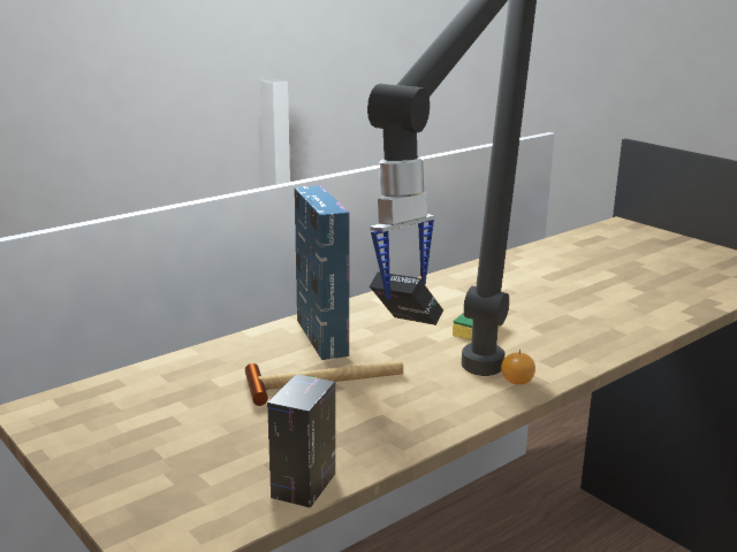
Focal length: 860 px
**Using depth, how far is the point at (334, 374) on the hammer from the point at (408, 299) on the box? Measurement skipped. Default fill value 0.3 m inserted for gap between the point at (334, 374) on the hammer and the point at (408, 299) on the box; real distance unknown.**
approx 0.4 m

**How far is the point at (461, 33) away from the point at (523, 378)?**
Just about 0.6 m.

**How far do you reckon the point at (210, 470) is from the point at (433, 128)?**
roughly 3.6 m

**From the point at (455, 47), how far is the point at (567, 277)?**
Estimated: 0.9 m.

